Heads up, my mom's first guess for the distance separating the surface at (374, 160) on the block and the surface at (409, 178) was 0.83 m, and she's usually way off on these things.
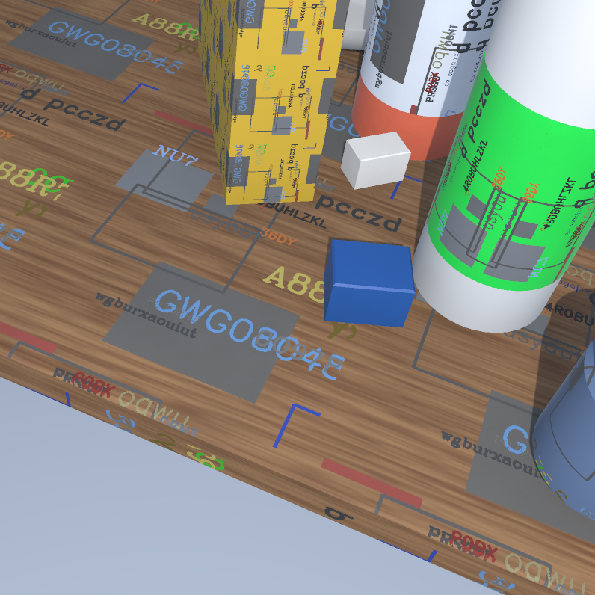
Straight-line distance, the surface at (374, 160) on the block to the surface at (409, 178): 0.043 m.
